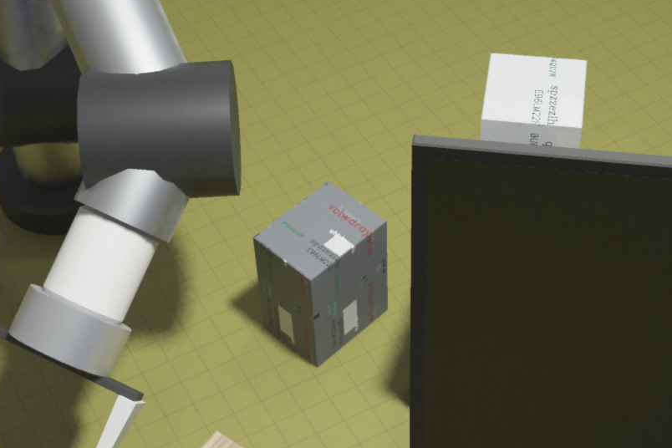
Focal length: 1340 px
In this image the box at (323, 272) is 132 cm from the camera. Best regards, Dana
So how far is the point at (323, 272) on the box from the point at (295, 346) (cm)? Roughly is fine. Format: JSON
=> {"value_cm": 14}
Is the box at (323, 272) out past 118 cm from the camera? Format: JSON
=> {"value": true}
